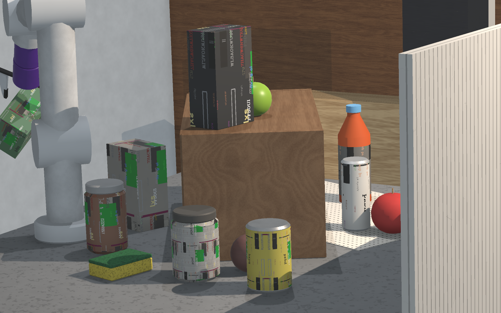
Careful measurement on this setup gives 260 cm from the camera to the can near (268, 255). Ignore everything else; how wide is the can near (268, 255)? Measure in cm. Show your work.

Distance ≈ 260.0 cm (your figure)
Edges: (246, 256), (290, 255)
Size in pixels = √((290 − 246)² + (256 − 255)²) = 44 px
Focal length ≈ 1590 px
Actual size = distance × size in pixels ÷ focal length = 260.0 × 44 ÷ 1590 = 7.2 cm
